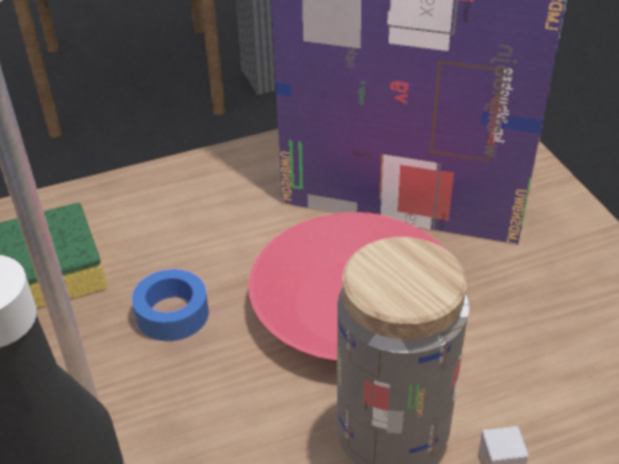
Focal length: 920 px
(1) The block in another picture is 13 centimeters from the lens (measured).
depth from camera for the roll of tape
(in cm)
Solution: around 59.7 centimeters
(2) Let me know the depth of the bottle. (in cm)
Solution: around 35.8 centimeters
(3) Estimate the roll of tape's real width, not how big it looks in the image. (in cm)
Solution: around 4.9 centimeters
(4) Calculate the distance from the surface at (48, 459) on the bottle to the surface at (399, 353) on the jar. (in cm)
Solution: around 17.6 centimeters
